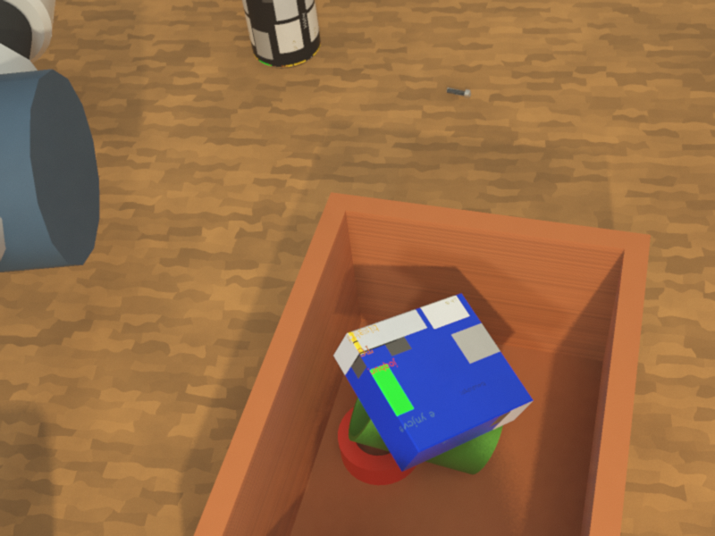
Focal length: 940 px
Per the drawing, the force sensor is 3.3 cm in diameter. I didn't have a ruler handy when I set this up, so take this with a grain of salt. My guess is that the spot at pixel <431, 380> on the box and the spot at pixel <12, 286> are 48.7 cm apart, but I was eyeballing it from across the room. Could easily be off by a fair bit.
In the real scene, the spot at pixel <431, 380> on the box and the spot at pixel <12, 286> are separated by 39 cm, point to point.
